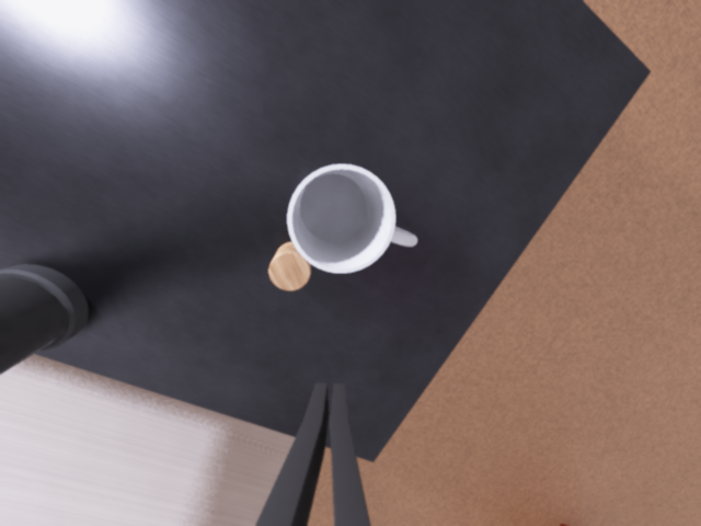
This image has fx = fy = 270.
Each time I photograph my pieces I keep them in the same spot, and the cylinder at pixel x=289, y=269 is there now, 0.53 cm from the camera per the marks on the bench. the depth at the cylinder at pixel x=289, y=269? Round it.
That 0.53 cm doesn't fit this picture. I'd estimate 26 cm.
